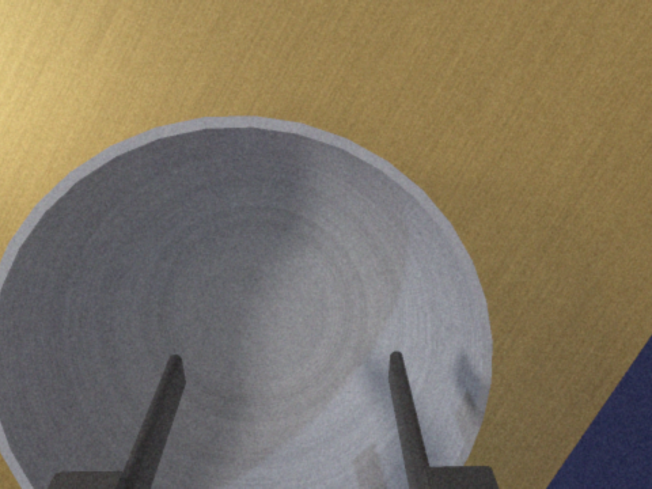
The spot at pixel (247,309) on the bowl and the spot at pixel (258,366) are 26mm apart.
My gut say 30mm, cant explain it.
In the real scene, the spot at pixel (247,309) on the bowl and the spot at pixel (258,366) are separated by 26mm, point to point.
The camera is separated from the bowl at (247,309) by 200mm.
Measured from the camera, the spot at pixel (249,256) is 196mm away.
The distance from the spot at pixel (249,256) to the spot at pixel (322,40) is 90mm.
